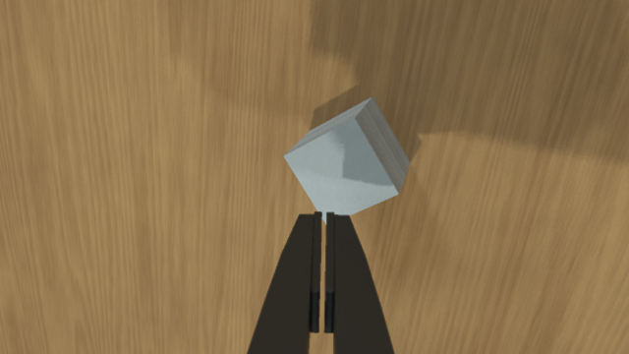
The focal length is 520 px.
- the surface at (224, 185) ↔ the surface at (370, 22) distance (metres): 0.082
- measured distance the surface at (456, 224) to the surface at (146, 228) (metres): 0.126
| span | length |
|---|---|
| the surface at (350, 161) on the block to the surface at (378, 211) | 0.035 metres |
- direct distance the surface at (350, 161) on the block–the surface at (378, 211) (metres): 0.035
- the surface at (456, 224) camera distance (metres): 0.16
